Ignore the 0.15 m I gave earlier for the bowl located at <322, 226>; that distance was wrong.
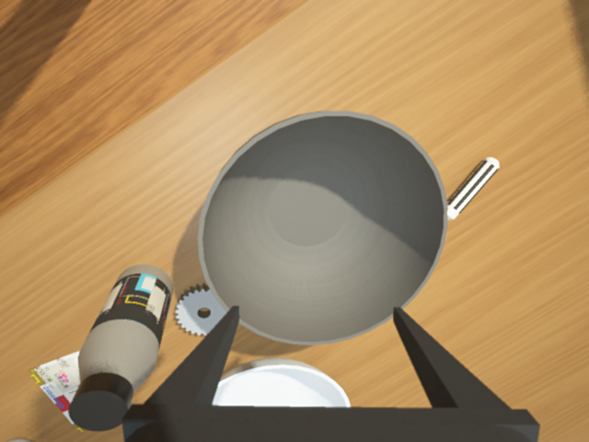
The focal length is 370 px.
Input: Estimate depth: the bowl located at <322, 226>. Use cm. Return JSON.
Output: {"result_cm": 31.5}
